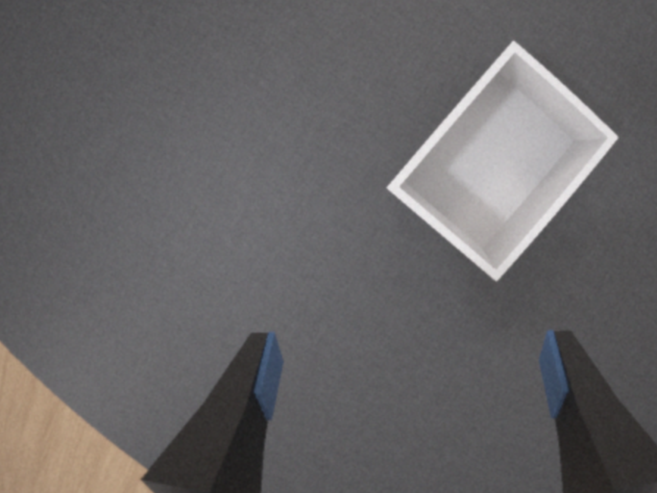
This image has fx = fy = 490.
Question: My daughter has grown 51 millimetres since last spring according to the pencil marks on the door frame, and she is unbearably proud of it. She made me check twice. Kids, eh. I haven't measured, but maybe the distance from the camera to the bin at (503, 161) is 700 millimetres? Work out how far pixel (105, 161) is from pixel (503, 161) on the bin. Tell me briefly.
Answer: ~268 millimetres

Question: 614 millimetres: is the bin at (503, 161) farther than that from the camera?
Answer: no

